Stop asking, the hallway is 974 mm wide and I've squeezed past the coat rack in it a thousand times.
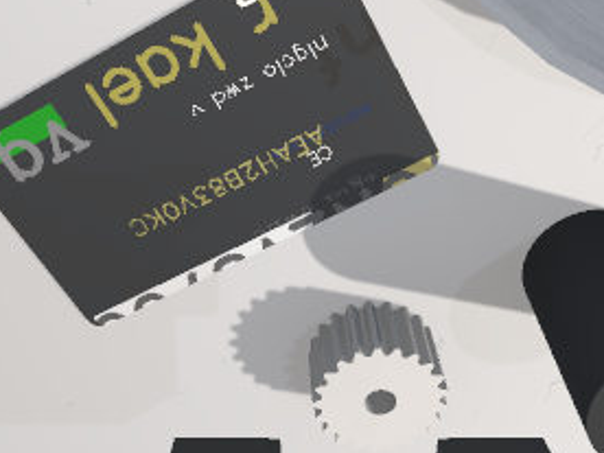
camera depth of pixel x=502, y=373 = 236 mm
